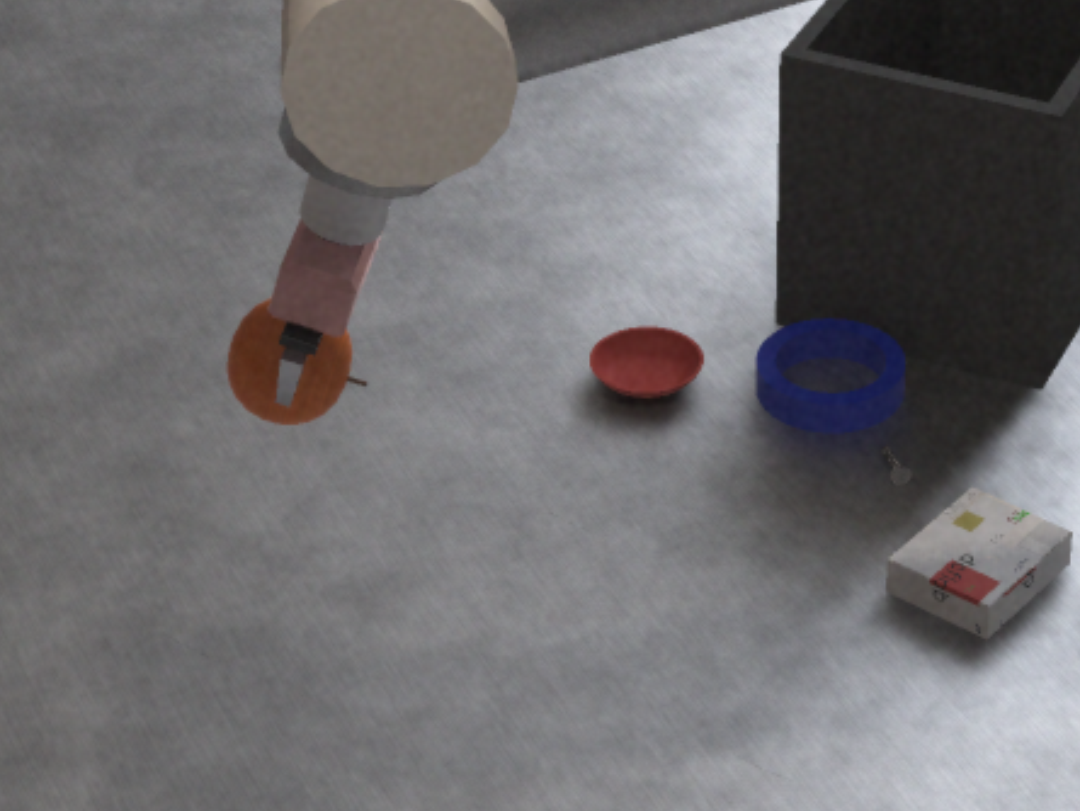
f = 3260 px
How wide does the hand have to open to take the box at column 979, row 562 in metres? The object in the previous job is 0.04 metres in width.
0.09 metres
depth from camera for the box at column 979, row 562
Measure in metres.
2.05 metres
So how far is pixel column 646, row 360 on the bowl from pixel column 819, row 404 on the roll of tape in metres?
0.14 metres
